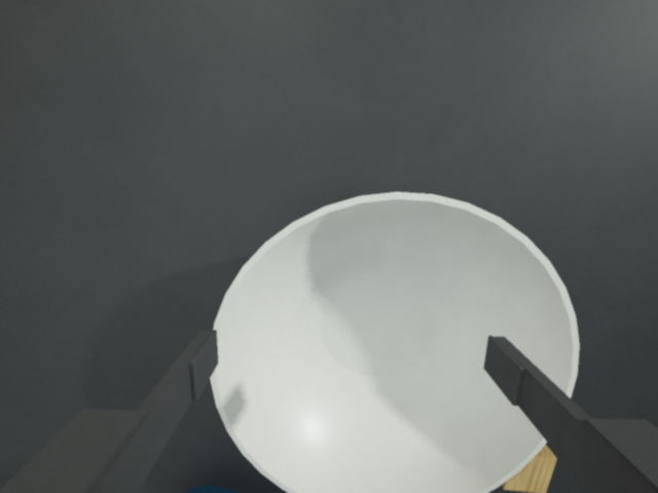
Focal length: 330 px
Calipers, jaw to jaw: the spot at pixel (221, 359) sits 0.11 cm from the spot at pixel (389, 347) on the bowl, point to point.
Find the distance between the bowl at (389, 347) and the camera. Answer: 0.218 metres from the camera.
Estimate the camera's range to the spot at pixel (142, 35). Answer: Its depth is about 0.179 metres.
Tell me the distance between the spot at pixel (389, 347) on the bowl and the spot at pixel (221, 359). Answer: It looks closer to 0.108 metres, so I'd double-check that 0.11 cm.
